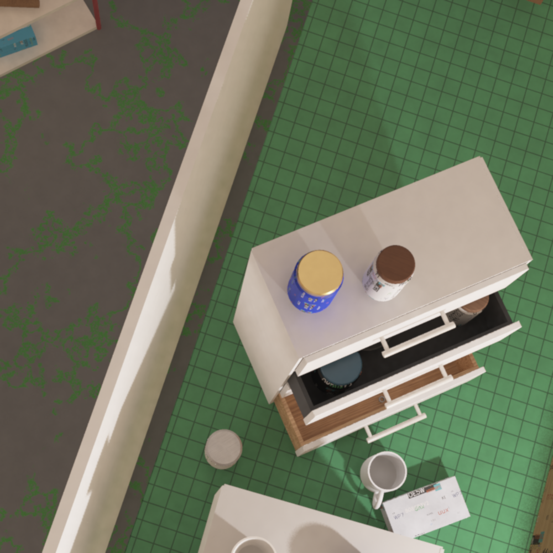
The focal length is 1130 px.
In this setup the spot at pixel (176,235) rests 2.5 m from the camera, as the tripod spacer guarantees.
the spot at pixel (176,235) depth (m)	2.5
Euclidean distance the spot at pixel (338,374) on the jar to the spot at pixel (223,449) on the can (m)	0.5
